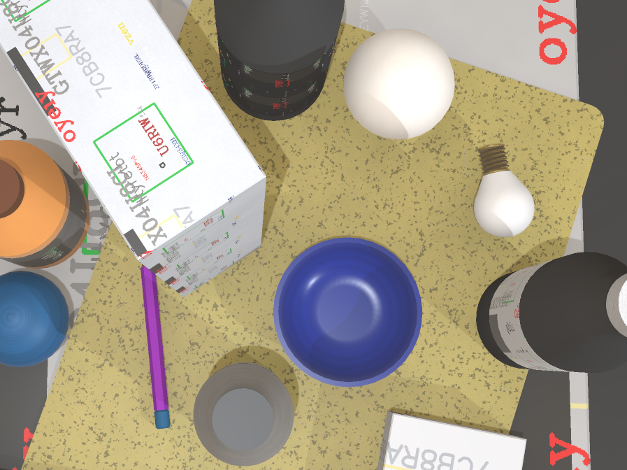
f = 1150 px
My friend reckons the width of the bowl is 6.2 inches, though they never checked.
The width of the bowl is 3.5 inches.
